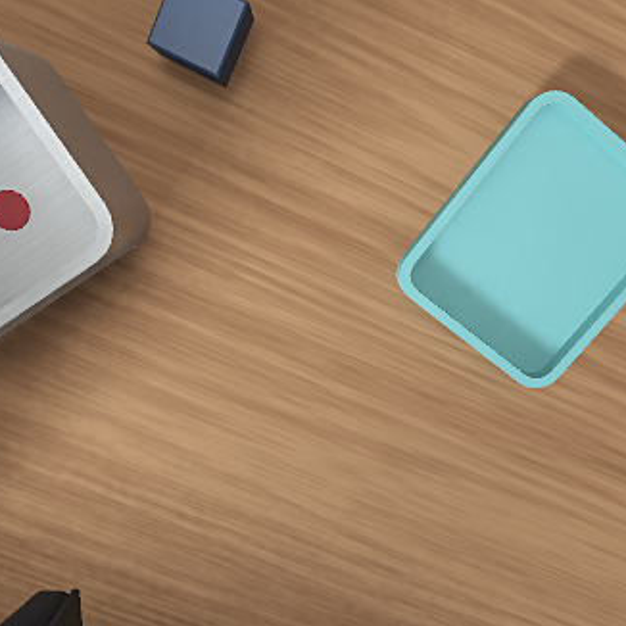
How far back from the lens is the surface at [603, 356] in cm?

43.2 centimetres.

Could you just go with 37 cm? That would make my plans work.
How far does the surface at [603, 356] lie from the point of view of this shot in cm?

43.2 centimetres.

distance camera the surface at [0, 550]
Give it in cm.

45.5 centimetres.

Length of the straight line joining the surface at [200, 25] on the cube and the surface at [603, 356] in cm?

32.3 centimetres.

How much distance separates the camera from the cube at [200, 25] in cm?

34.8 centimetres.

